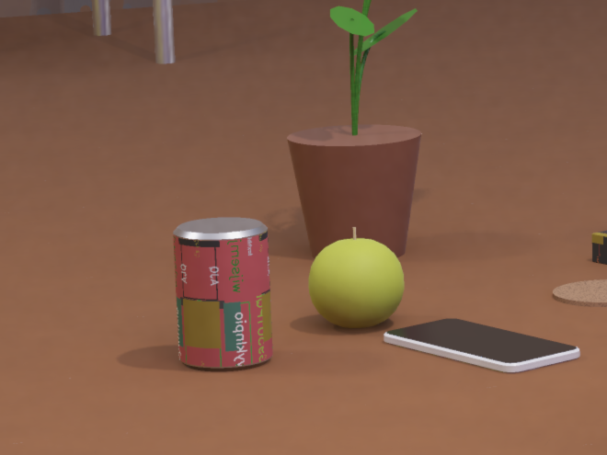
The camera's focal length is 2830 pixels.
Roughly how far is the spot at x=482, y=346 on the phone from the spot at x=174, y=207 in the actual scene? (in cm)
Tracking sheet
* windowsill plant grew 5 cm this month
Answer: 75 cm.
